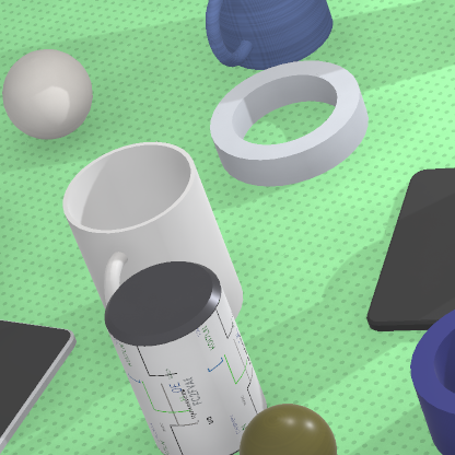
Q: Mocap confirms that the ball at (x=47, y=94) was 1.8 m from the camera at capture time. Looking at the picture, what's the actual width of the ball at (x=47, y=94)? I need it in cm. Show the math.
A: Depth = 180.0 cm (as stated)
Edges: (2, 94), (92, 94)
Size in pixels = 92 − 2 = 90 px
Focal length ≈ 2810 px
True size = depth × size in pixels ÷ focal length = 180.0 × 90 ÷ 2810 = 5.8 cm
